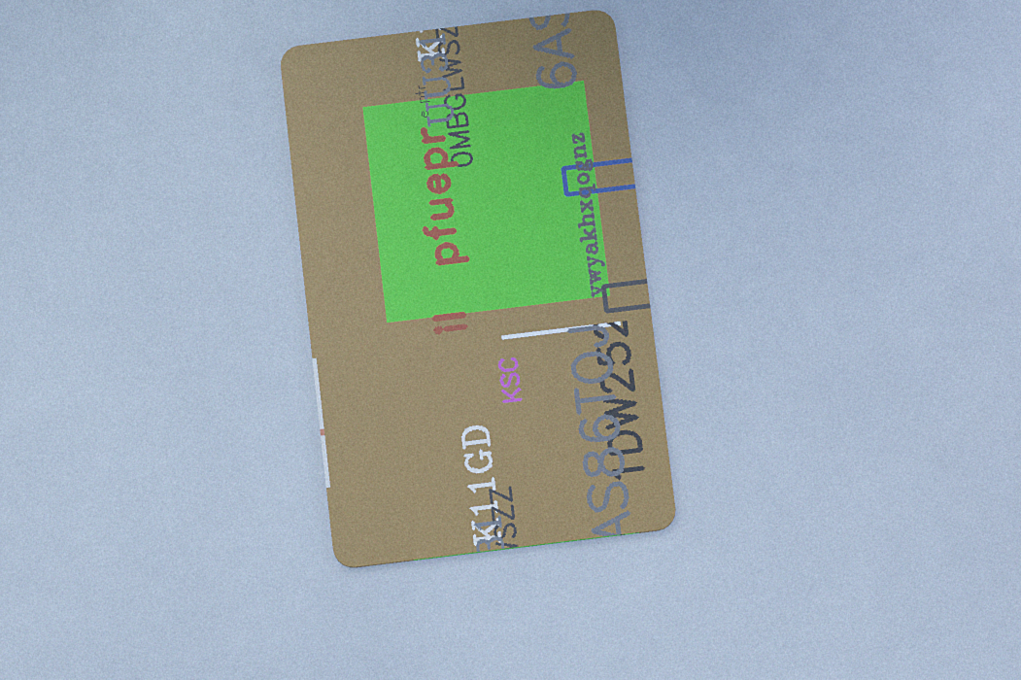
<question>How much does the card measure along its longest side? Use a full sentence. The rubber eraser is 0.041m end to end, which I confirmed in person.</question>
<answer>The span of the card along its longest direction is 0.086m.</answer>
